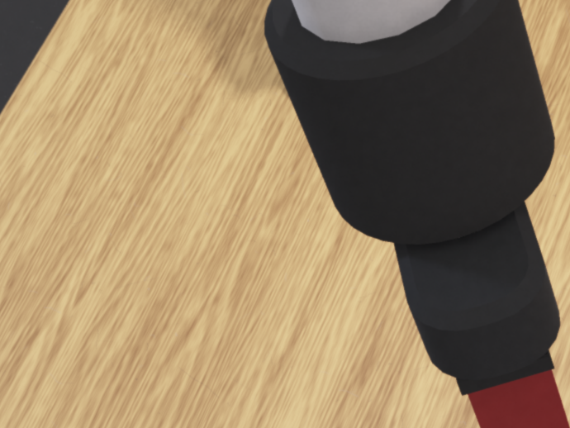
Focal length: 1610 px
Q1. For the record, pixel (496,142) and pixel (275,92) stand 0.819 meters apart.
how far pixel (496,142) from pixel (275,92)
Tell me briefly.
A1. 0.819 meters, as you mentioned.

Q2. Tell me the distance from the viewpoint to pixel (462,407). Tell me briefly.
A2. That's 1.092 meters.

